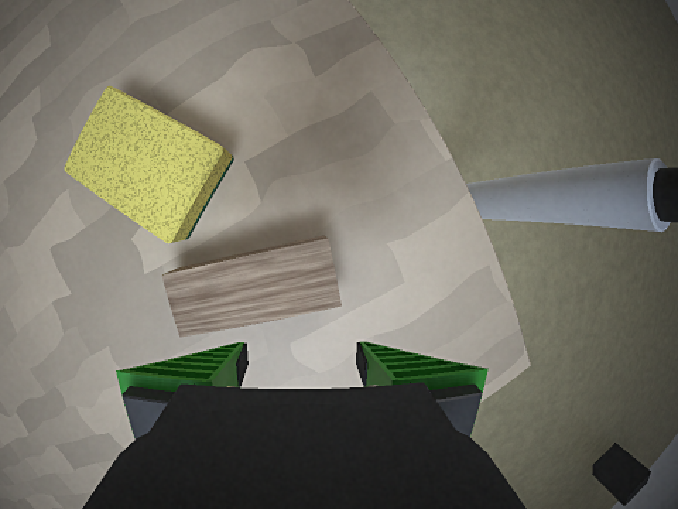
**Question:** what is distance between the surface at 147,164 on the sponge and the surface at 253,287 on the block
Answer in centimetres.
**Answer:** 10.5 cm

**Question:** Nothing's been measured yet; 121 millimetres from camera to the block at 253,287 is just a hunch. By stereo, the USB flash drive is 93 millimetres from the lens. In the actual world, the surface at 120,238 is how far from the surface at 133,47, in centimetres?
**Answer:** 16.3 cm

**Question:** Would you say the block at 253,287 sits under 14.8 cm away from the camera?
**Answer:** no

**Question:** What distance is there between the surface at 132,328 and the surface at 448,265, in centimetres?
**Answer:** 25.8 cm

